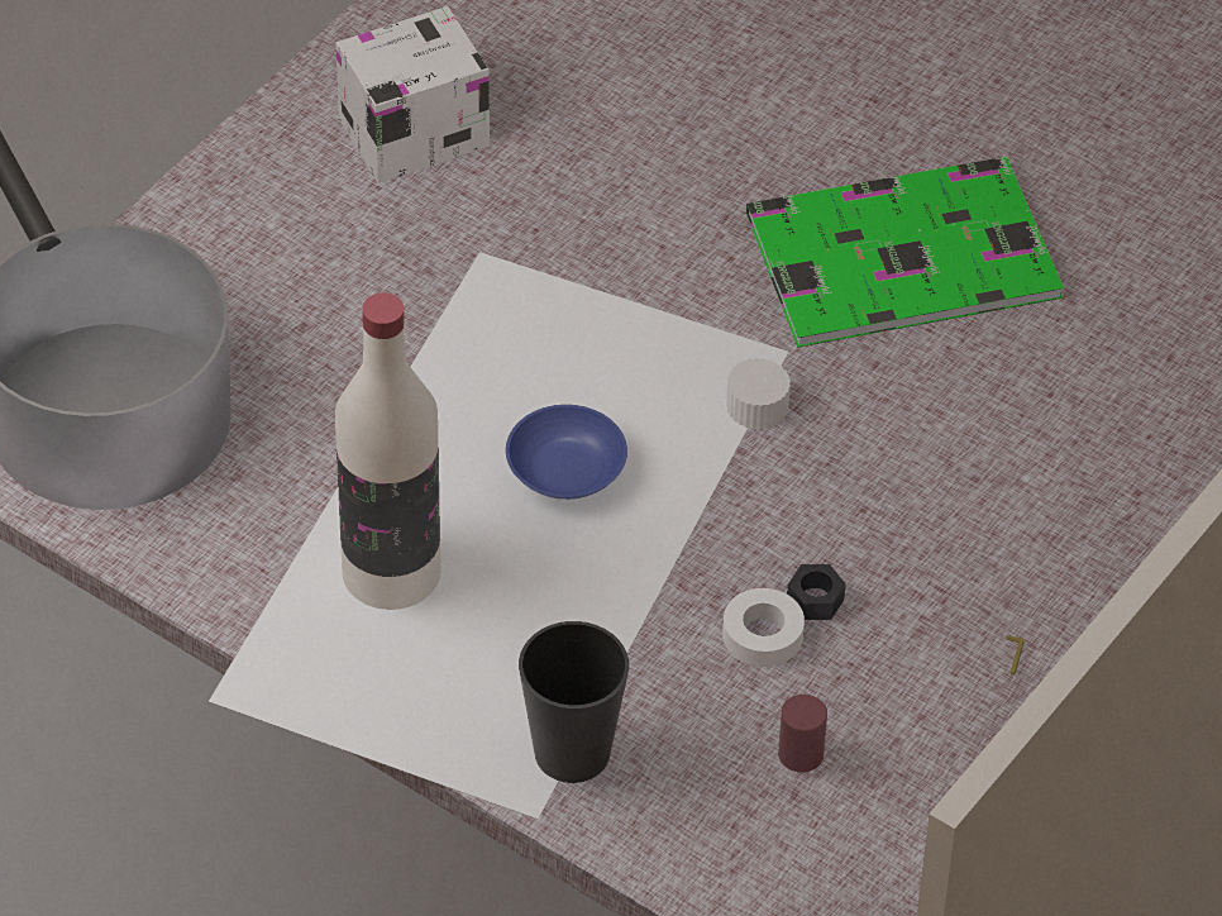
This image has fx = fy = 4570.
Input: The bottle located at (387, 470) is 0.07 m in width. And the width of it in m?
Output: The bottle located at (387, 470) has a width of 0.07 m.
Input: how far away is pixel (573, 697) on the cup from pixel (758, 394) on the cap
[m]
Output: As the crow flies, pixel (758, 394) on the cap to pixel (573, 697) on the cup is 0.31 m.
